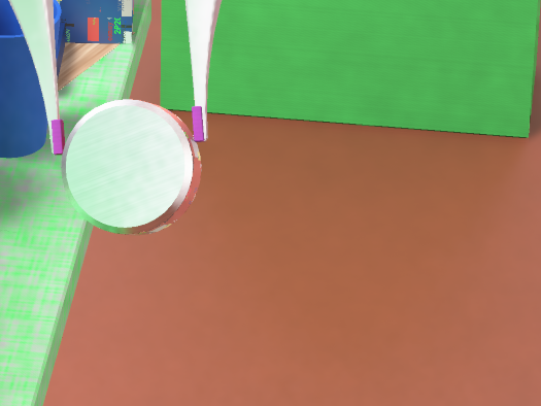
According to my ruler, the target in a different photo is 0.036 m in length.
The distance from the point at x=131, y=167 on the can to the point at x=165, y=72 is 2.39 m.
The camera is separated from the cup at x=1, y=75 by 2.98 m.
